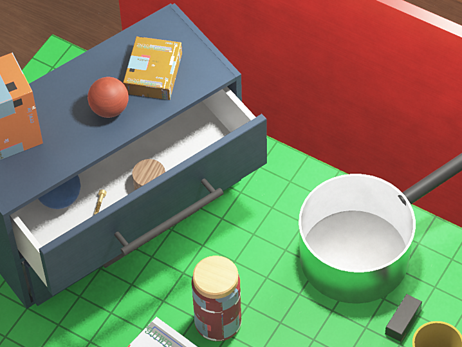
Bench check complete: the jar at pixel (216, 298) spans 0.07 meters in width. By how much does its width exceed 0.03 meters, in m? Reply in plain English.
That would be 0.04 meters.
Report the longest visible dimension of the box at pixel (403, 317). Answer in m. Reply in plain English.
The true length of the box at pixel (403, 317), not its pixel size, is 0.07 meters.
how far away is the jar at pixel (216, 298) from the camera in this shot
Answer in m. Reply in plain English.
Along the camera's viewing axis, the jar at pixel (216, 298) is 2.34 meters out.
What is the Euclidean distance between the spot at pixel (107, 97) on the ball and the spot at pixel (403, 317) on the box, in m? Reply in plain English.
In the real scene, the spot at pixel (107, 97) on the ball and the spot at pixel (403, 317) on the box are separated by 0.56 meters, point to point.
